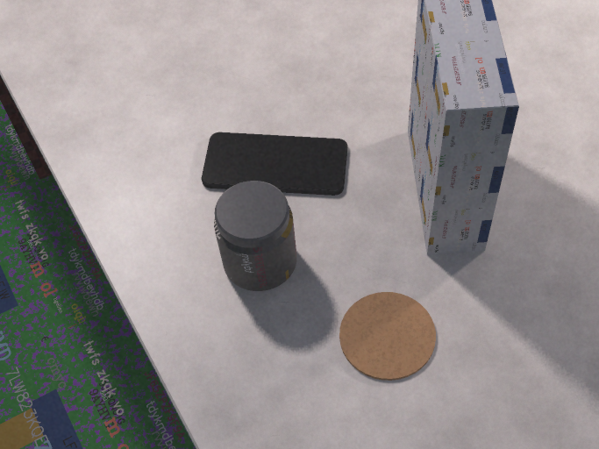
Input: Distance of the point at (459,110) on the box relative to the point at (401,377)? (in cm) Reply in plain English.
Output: Somewhere around 26.3 cm.
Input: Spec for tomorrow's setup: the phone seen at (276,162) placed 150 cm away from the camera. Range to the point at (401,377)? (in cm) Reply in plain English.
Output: That's 81.7 cm.
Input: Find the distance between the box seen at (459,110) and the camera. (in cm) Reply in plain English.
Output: Maybe 70.9 cm.
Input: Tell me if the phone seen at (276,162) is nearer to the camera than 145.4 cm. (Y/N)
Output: Y
